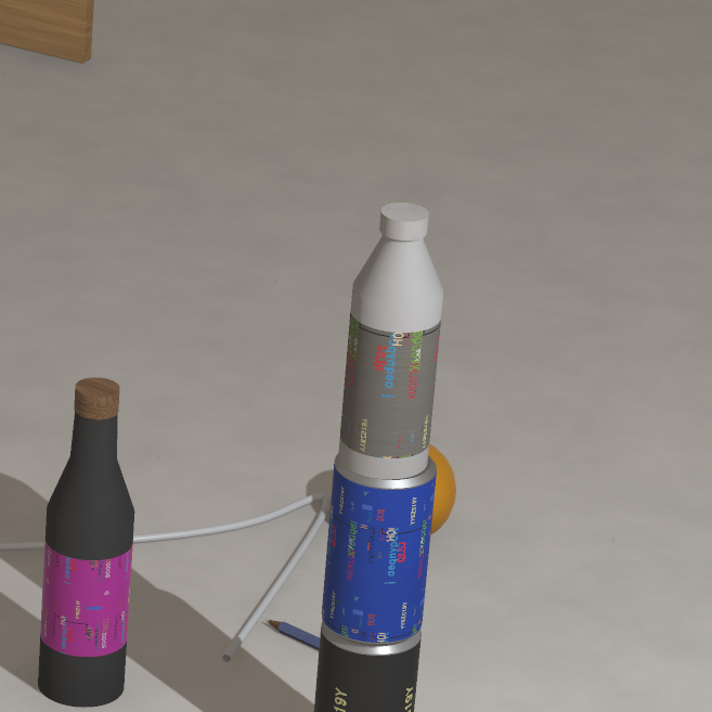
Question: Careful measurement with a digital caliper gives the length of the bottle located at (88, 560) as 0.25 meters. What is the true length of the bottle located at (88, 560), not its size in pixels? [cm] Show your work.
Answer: Real size ≈ 25.0 cm (given)
There's nothing to calculate: the length is 25.0 cm.
